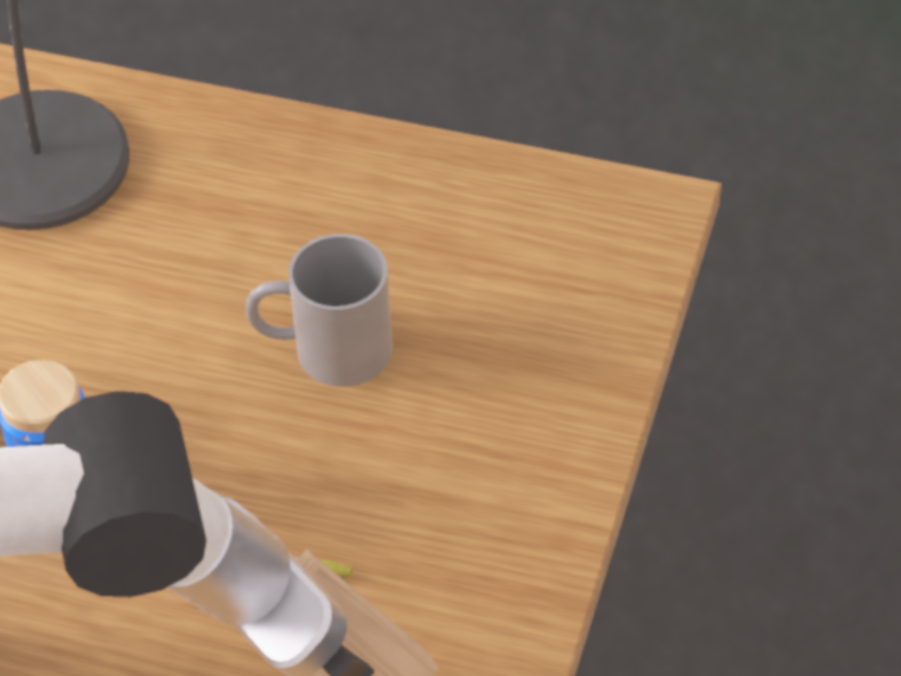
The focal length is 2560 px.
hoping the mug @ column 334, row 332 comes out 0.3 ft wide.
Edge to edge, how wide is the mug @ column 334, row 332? The mug @ column 334, row 332: about 0.4 ft.
